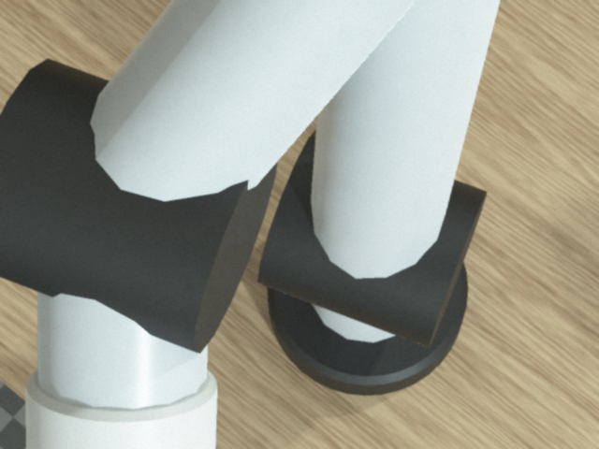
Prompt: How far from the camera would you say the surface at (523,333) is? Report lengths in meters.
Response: Roughly 1.06 m

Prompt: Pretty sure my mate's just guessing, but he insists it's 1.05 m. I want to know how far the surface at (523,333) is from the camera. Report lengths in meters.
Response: Roughly 1.06 m

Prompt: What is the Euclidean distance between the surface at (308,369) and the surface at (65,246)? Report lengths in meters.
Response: Roughly 0.38 m

